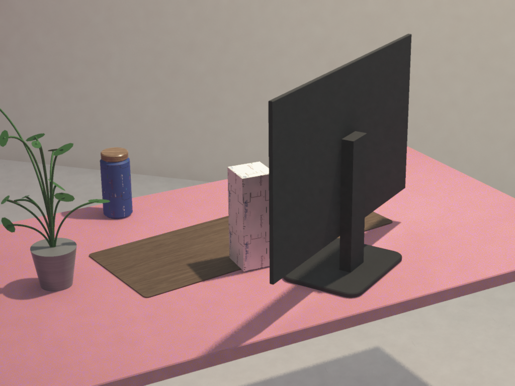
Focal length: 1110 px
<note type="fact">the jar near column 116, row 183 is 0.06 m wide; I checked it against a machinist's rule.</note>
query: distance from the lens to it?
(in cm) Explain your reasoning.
True size ≈ 6.0 cm (as stated)
Edge pixels: (101, 184), (130, 182)
Size in pixels = √((130 - 101)² + (184 - 182)²) = 29 px
Depth = focal length × true size / size in pixels = 1110 × 6.0 / 29 = 229.7 cm
